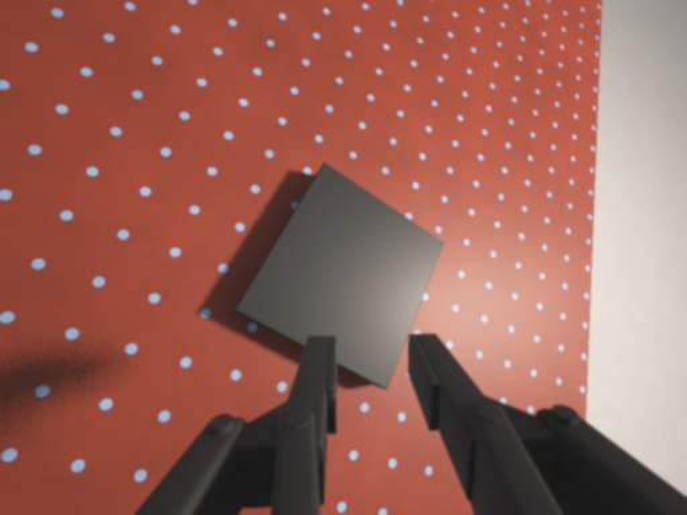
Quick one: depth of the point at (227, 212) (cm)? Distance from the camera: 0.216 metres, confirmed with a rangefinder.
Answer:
21.6 cm
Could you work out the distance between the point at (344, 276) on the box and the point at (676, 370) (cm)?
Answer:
195.9 cm
